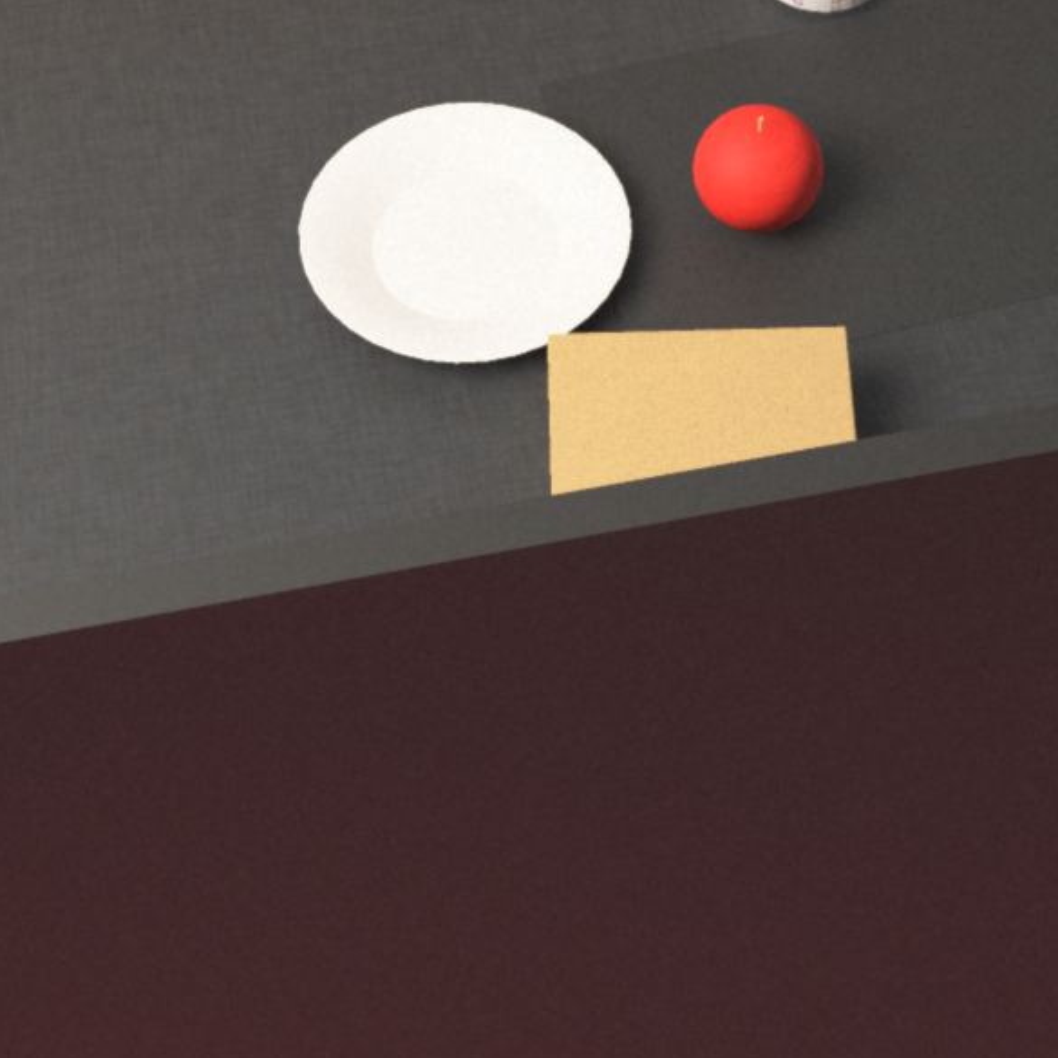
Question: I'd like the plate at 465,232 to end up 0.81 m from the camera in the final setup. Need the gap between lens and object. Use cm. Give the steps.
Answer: True size ≈ 19.0 cm
Edges: (301, 232), (630, 232)
Apparent size = 630 − 301 = 329 px
Focal length ≈ 3260 px
Distance from the camera = focal length × true size ÷ apparent size = 3260 × 19.0 ÷ 329 = 188.3 cm
